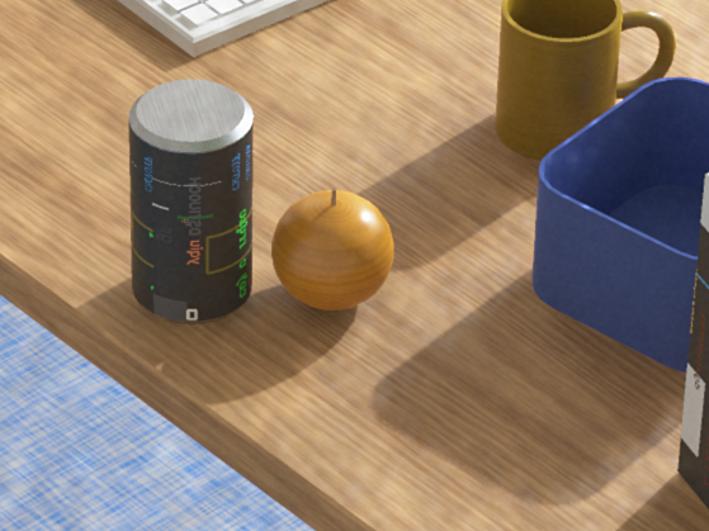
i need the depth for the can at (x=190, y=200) Around 201 centimetres.
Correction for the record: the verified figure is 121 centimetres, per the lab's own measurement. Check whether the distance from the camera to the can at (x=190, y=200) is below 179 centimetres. yes
